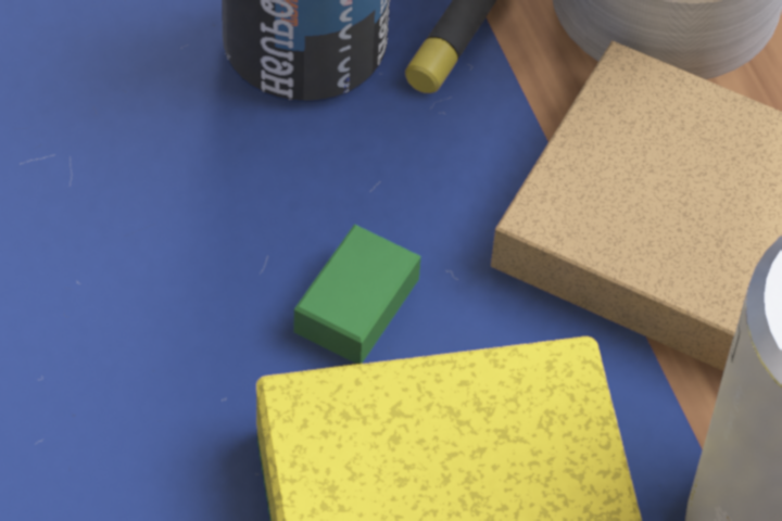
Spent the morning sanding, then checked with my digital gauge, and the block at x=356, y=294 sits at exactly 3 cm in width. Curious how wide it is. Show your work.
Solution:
Physical size = 3.0 cm (from the question)
There's nothing to calculate: the width is 3.0 cm.
